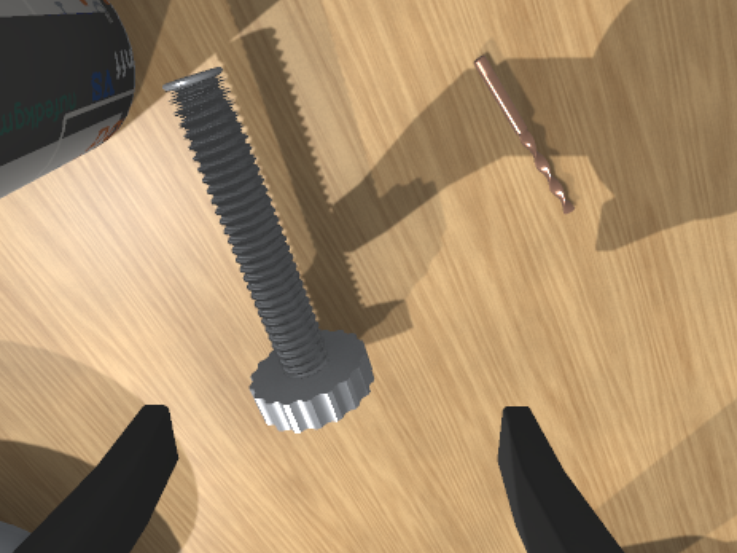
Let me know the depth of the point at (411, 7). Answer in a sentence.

It's roughly 15 centimeters from the lens.

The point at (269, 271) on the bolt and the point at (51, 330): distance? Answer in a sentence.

The distance is about 9.4 centimeters.

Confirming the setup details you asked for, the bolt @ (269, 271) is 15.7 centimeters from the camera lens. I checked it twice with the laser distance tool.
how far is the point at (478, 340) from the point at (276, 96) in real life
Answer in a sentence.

It comes to 10.3 centimeters.

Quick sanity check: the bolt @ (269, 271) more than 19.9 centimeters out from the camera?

No.

